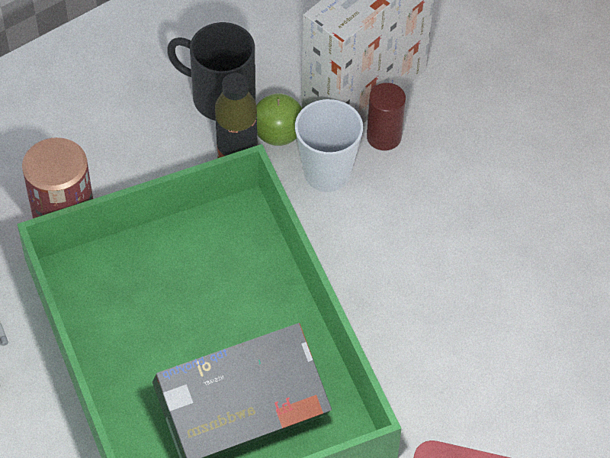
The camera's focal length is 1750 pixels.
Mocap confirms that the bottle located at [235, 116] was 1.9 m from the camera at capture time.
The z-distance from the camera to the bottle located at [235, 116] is 1.9 m.
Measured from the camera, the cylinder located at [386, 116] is 1.95 m away.
